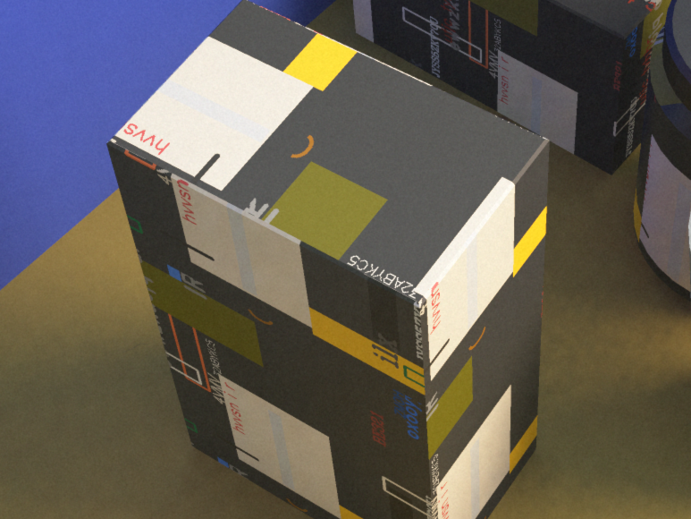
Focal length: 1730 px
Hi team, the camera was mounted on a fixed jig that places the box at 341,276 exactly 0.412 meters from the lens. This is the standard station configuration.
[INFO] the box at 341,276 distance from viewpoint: 0.412 meters
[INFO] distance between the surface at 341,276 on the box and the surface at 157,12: 0.208 meters
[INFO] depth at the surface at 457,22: 0.612 meters
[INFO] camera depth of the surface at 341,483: 0.508 meters
